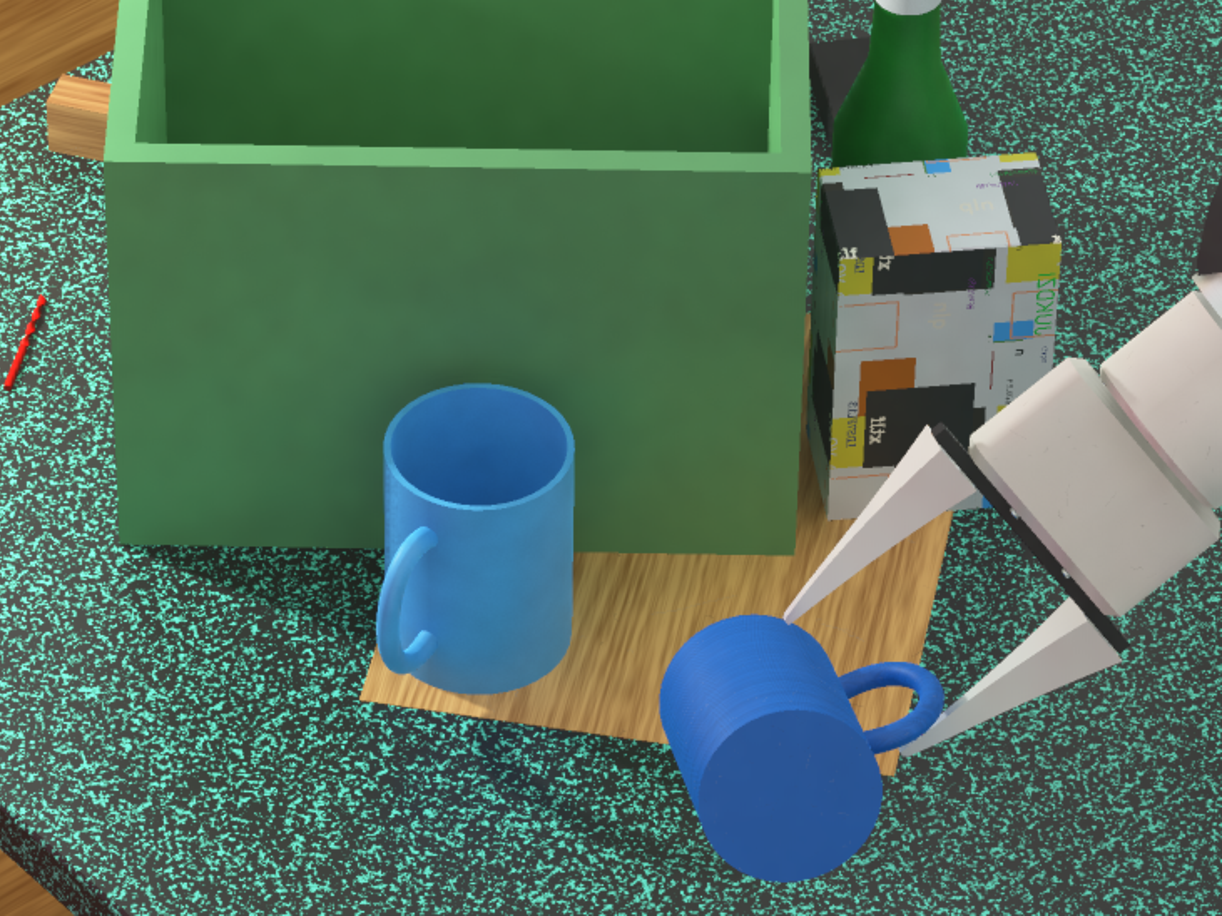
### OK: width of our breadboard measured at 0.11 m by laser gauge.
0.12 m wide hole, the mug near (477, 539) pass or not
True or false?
True

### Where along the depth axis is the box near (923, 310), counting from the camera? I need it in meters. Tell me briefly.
Somewhere near 3.04 m.

